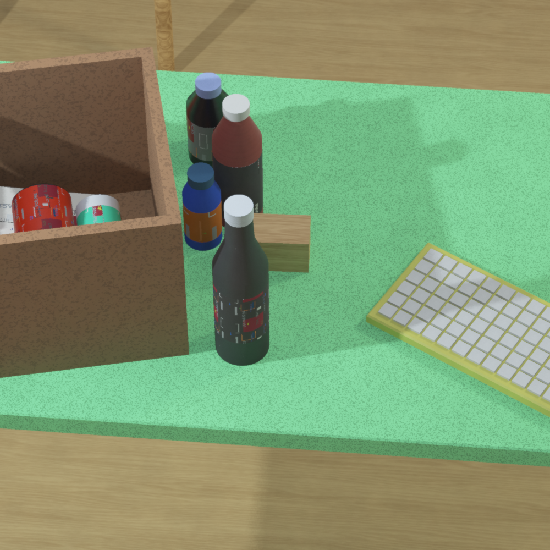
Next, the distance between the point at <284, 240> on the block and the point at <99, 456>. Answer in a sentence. From the point at <284, 240> on the block to the point at <99, 456> it is 0.94 m.
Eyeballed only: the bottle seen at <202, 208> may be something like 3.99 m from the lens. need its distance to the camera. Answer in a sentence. The bottle seen at <202, 208> is at a depth of 2.49 m.
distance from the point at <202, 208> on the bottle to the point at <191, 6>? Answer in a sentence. The 3D distance between the point at <202, 208> on the bottle and the point at <191, 6> comes to 1.53 m.
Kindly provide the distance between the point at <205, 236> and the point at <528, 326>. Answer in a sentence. The vector from the point at <205, 236> to the point at <528, 326> has a length of 0.38 m.
